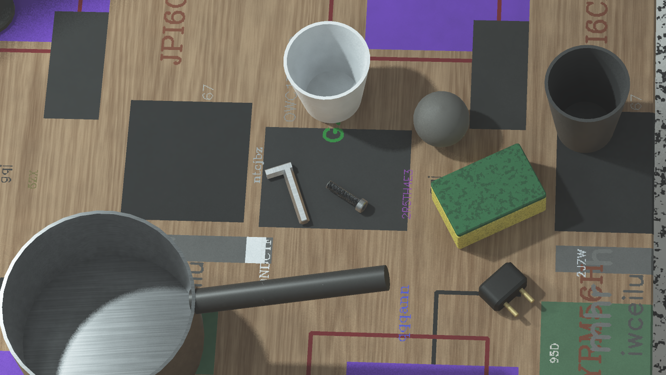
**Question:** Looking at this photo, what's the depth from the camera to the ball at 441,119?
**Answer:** ~2.44 m.

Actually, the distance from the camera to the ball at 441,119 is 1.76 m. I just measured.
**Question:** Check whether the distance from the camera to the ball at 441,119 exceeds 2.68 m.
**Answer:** Nope.

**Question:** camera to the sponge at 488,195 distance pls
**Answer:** ~1.75 m.

